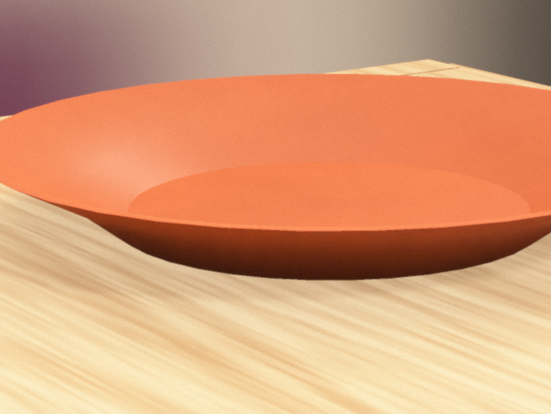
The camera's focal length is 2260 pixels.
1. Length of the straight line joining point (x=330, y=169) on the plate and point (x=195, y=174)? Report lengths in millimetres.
37
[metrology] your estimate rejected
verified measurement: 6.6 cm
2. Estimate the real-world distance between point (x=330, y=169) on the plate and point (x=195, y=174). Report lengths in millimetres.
66
